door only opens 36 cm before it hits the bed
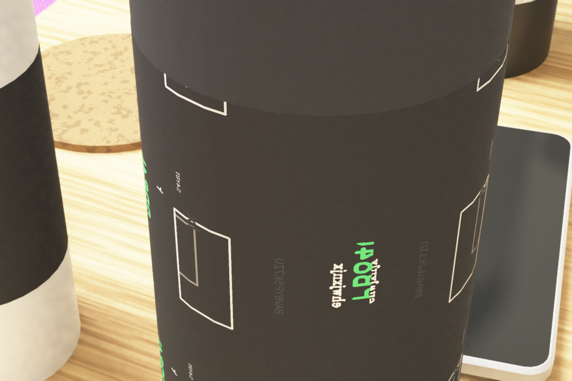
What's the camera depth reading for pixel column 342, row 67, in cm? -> 21.6
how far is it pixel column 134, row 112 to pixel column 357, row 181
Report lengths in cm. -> 27.8
